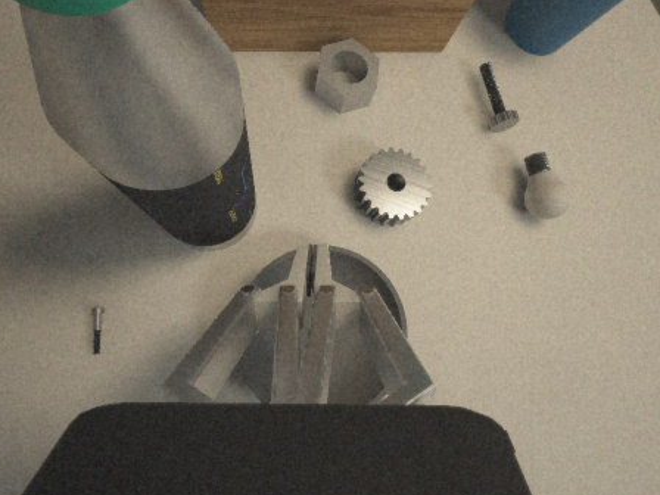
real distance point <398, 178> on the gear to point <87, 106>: 17.5 centimeters.
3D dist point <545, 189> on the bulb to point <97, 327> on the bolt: 27.1 centimeters.
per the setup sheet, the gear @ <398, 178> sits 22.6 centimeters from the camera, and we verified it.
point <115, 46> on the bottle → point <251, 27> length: 17.8 centimeters.
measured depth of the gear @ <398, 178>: 22.6 centimeters.
